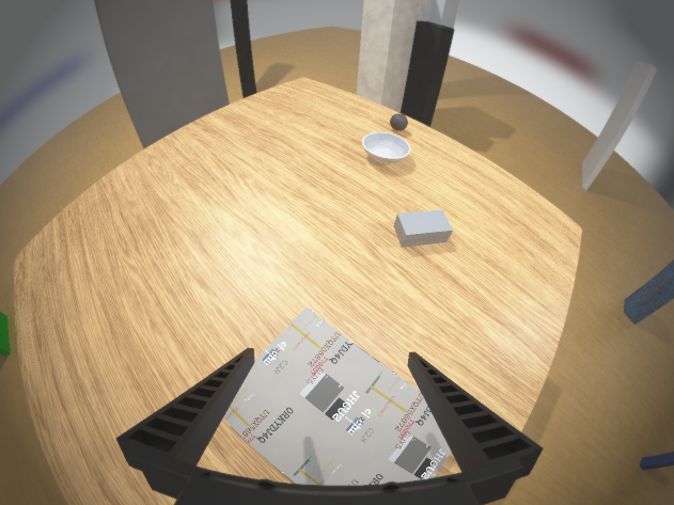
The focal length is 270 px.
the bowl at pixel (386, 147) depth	19.6 inches
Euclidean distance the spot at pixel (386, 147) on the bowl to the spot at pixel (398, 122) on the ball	3.2 inches
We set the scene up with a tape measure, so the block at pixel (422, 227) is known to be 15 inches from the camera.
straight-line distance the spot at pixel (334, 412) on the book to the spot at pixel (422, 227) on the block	10.7 inches
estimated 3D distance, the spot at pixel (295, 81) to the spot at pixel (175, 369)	34.2 inches
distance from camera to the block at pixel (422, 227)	15 inches
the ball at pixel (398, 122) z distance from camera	22.1 inches
